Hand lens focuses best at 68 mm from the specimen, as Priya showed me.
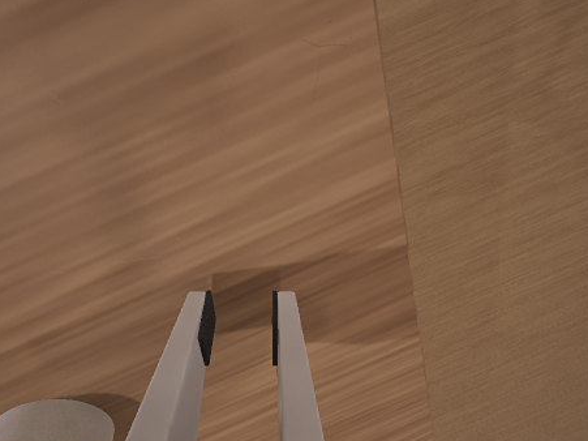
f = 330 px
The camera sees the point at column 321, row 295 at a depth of 145 mm.
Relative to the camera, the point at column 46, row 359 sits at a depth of 118 mm.
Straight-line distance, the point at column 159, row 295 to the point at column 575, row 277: 2164 mm.
